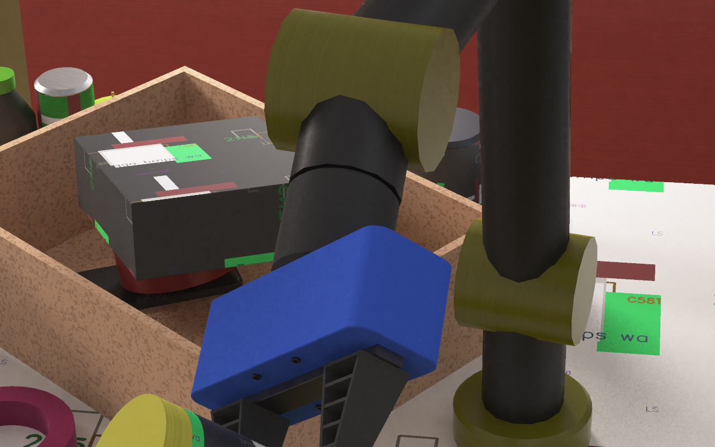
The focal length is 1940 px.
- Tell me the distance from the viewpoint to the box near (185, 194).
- approximately 148.3 cm
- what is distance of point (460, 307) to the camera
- approximately 142.3 cm
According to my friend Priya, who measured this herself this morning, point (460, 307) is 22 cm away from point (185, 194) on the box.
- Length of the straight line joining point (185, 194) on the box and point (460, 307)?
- 22 cm
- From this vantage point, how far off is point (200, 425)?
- approximately 86.7 cm
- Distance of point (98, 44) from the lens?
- approximately 212.3 cm
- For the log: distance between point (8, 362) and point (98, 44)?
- approximately 66.7 cm
